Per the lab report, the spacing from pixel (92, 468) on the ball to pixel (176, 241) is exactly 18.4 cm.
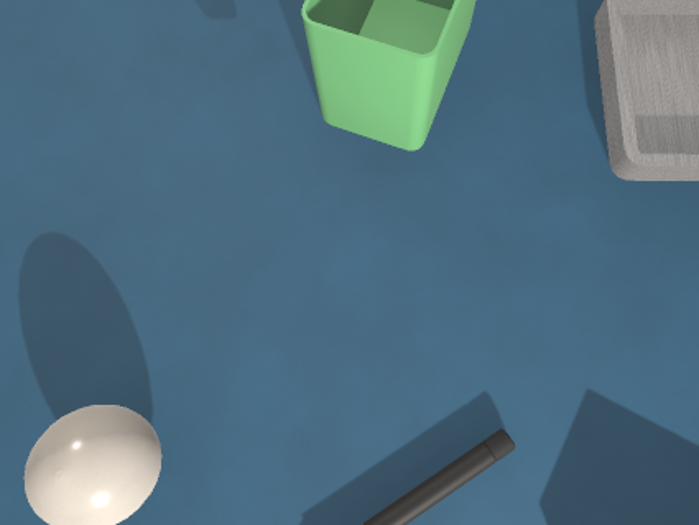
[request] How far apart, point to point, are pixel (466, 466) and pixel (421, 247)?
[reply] 16.9 cm
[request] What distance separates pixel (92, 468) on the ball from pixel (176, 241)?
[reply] 18.4 cm
